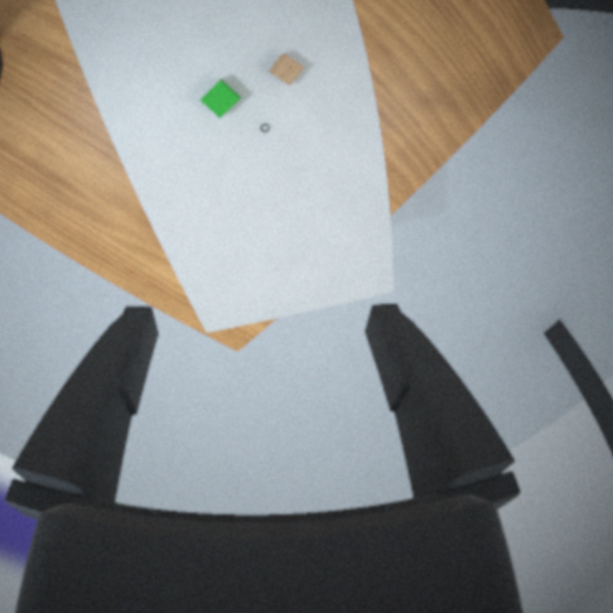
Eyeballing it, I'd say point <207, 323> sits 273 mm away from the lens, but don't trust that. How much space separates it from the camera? 501 mm
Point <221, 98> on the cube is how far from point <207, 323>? 331 mm
